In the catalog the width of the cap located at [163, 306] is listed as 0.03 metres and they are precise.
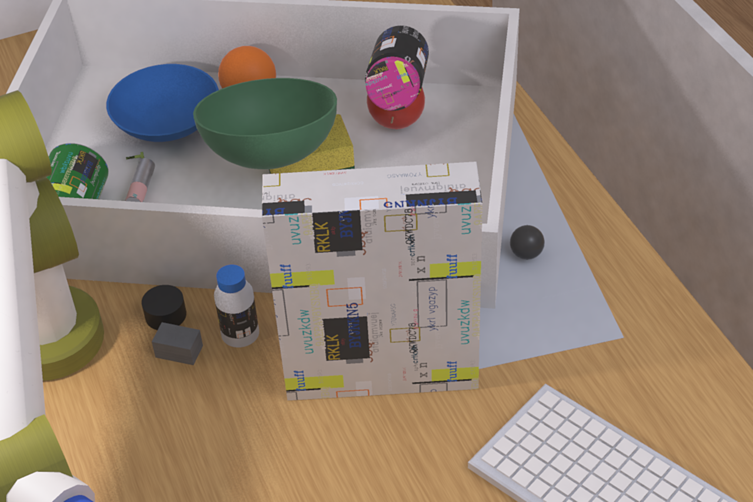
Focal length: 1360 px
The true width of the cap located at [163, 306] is 0.03 metres.
